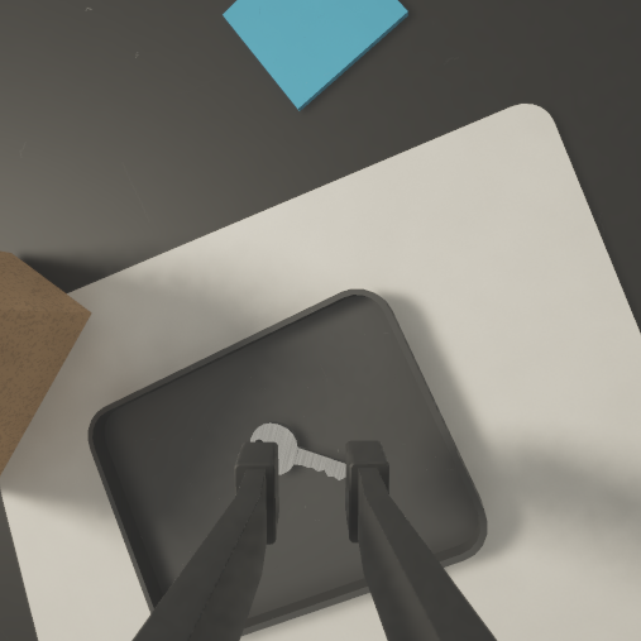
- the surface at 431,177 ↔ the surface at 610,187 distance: 6.2 centimeters
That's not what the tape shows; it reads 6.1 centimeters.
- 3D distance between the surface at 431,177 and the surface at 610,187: 6.1 centimeters
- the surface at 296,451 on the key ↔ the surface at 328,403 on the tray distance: 2.2 centimeters
